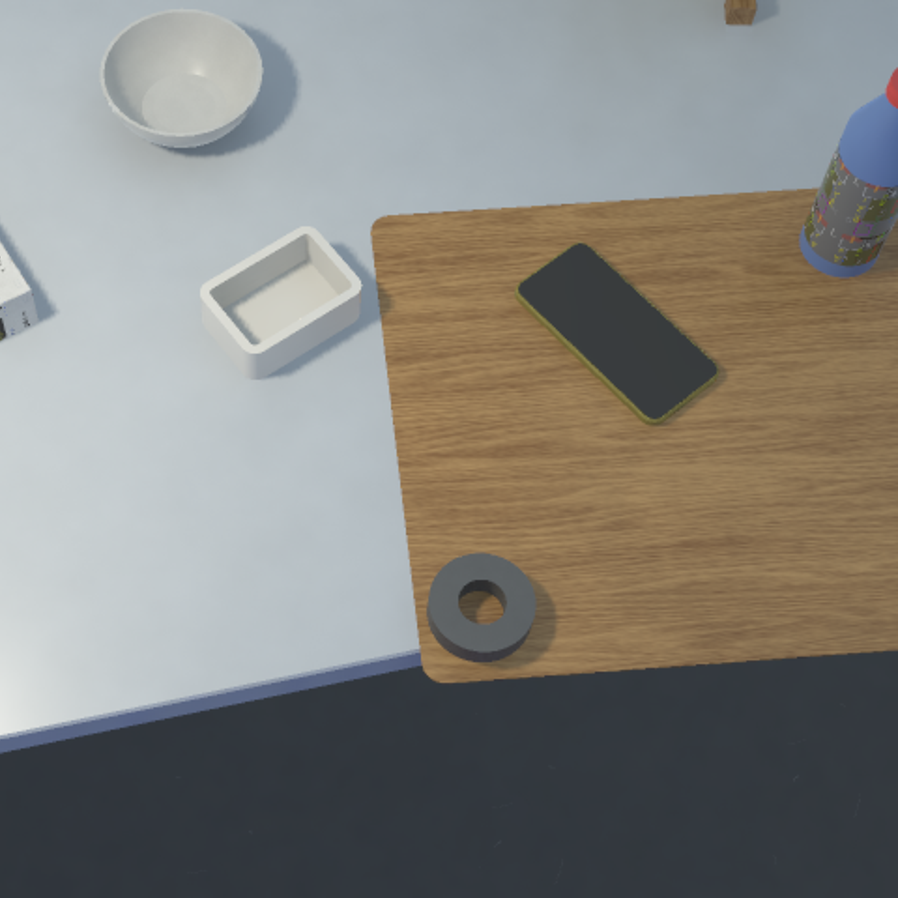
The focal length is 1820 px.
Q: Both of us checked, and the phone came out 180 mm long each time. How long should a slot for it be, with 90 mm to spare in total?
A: 270 mm.
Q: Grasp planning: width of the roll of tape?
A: Approx. 87 mm.
